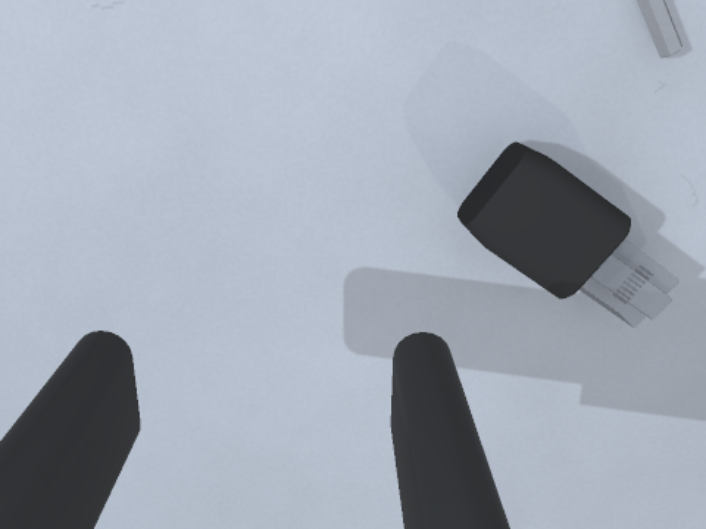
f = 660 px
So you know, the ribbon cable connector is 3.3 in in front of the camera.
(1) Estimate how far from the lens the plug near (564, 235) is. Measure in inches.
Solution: The plug near (564, 235) sits about 4.5 in away.
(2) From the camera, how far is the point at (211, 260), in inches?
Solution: It's about 4.9 in away.
